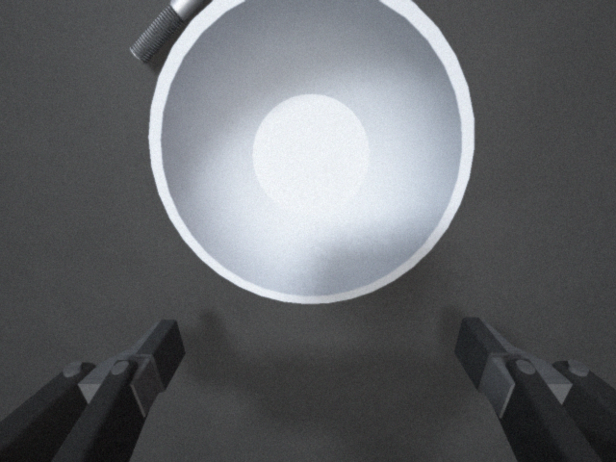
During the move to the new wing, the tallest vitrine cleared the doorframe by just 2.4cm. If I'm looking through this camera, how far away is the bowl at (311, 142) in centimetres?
Seen from the camera, the bowl at (311, 142) lies at a depth of 9.9cm.
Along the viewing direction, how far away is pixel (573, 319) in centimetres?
Pixel (573, 319) sits 13cm from the camera.
